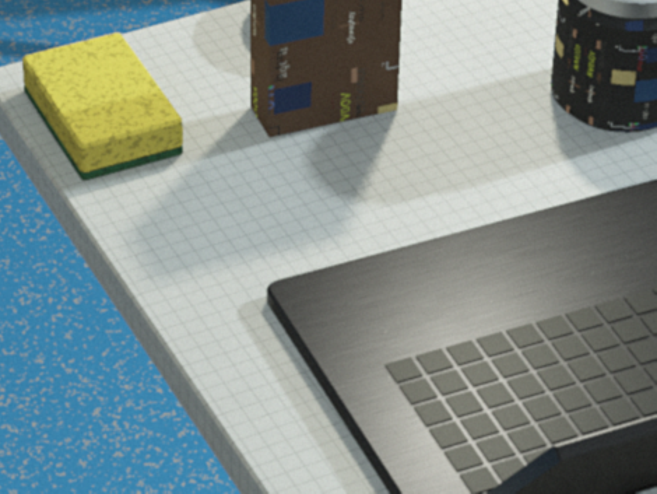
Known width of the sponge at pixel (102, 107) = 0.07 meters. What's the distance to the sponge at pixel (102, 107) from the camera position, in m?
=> 1.59
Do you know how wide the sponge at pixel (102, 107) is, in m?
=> 0.07
